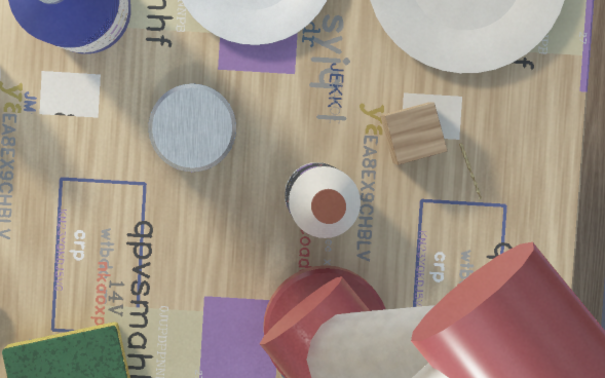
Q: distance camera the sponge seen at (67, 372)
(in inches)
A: 59
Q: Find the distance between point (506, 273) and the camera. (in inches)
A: 35.7
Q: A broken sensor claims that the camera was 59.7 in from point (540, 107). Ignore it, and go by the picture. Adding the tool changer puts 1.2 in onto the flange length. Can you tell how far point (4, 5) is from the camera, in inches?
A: 59.4
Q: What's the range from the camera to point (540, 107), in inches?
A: 60.6
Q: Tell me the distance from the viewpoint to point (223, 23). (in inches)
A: 59.3
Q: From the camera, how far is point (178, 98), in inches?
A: 58.5
